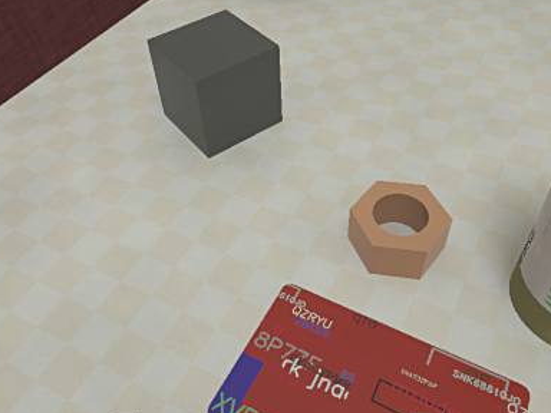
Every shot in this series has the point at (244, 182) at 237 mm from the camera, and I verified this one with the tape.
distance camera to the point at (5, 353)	188 mm.
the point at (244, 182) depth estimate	237 mm.
